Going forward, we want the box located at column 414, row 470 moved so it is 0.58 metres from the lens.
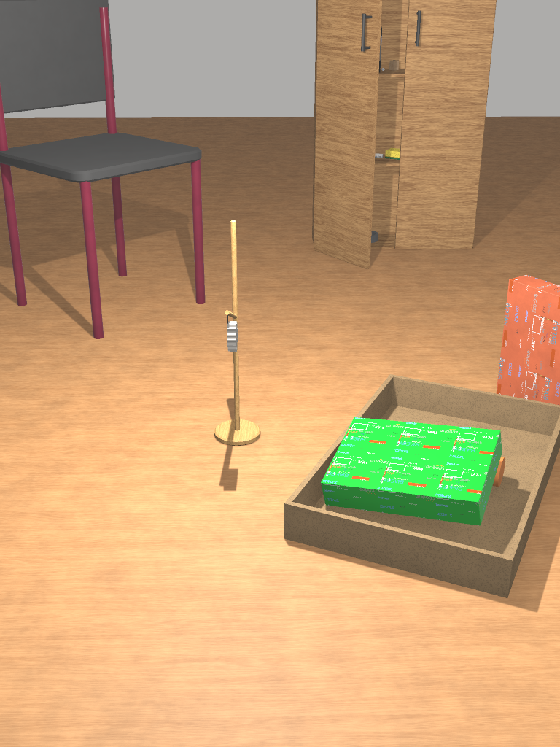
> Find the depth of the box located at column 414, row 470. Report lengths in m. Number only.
1.66
